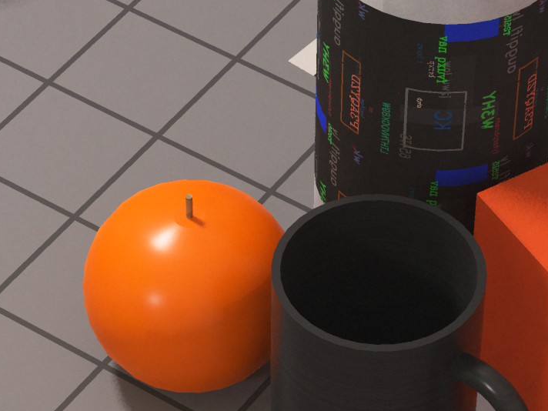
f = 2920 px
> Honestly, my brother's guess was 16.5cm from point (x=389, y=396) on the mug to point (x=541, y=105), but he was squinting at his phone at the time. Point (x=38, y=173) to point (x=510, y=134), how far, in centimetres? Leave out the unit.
21.5
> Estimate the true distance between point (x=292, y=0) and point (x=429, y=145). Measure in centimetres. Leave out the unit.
21.5
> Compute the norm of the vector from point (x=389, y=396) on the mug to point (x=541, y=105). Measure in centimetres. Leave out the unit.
13.7
